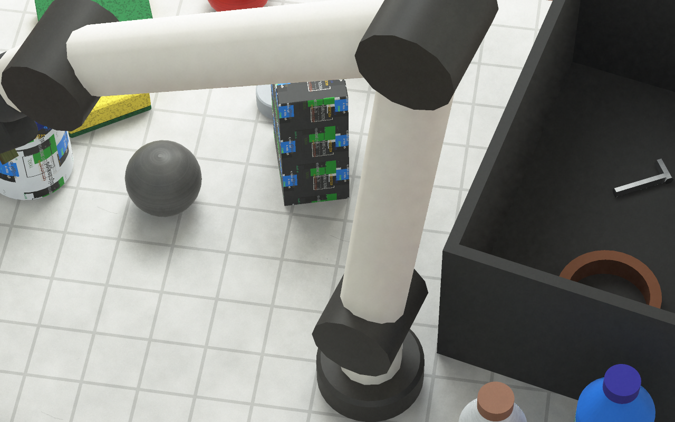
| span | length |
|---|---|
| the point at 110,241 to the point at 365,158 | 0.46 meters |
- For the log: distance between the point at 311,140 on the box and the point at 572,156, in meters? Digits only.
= 0.27
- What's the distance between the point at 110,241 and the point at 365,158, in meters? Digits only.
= 0.46
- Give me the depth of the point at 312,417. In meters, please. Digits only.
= 1.78
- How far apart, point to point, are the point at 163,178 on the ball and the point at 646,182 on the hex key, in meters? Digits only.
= 0.46
